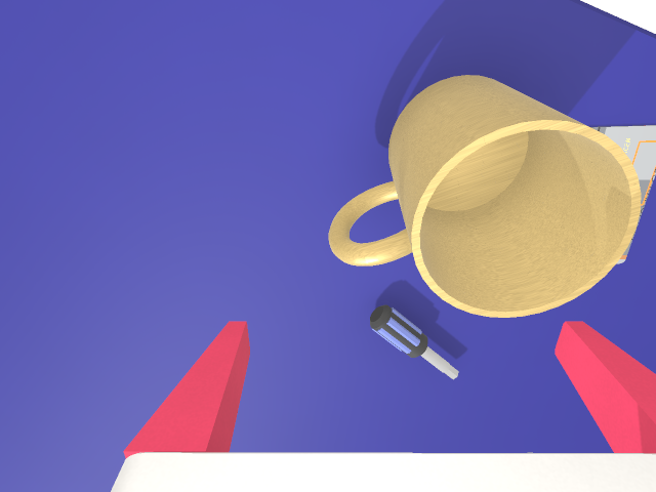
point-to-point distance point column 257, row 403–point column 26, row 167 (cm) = 23.1
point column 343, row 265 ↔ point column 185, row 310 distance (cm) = 11.8
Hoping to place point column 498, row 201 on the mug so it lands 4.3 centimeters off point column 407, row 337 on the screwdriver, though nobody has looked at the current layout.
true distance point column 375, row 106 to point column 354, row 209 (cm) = 5.8
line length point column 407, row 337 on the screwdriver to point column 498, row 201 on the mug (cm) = 10.4
